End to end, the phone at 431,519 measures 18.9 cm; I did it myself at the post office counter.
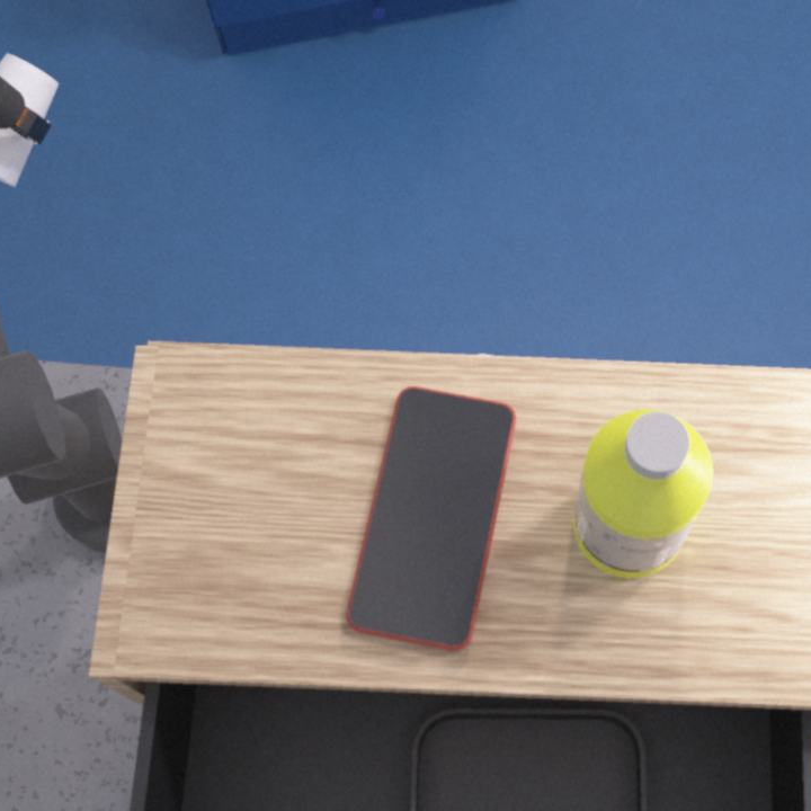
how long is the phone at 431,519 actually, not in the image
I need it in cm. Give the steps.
True span = 18.9 cm (from the question)
So the length is 18.9 cm.
